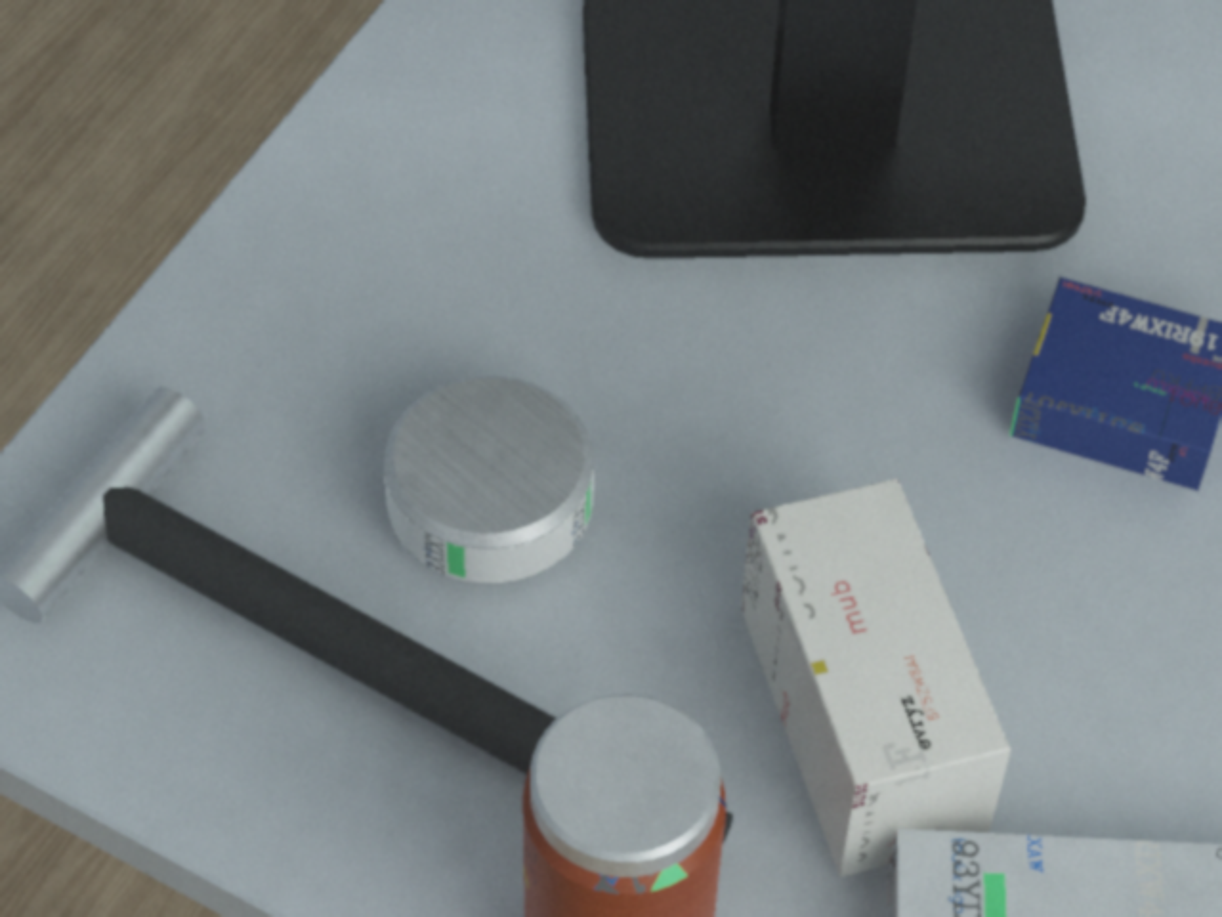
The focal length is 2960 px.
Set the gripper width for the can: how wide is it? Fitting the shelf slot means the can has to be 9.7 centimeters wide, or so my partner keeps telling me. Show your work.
Distance from the camera ~ 118.9 cm
Endpoints: (386, 480), (592, 480)
Apparent size = 592 - 386 = 206 px
True size = distance from the camera * apparent size / focal length = 118.9 * 206 / 2960 = 8.3 cm
